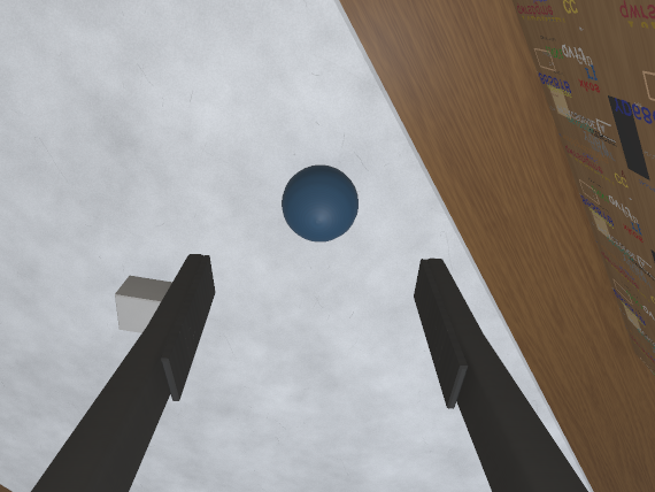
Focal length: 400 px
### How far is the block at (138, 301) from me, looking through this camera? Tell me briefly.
It's roughly 0.241 m from the lens.

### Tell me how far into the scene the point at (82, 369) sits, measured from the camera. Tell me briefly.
The depth is 0.308 m.

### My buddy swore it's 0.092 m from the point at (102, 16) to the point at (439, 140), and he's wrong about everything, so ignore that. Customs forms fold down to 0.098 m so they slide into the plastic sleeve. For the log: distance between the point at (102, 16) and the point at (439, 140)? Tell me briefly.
Approximately 0.933 m.

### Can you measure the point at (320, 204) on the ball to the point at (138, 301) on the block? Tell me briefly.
Looks like 0.138 m.

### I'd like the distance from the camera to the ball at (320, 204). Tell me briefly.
0.185 m from the camera.

